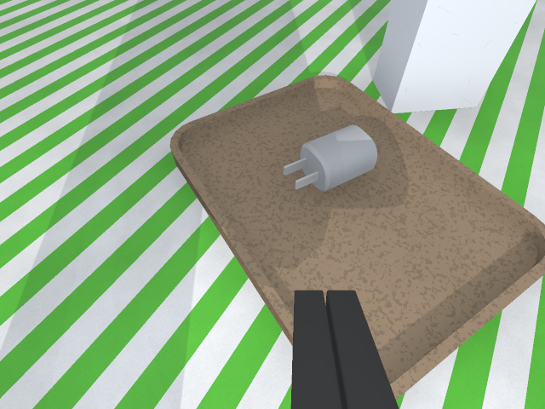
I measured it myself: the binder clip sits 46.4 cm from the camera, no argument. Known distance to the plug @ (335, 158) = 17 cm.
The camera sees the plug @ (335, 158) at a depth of 17 cm.
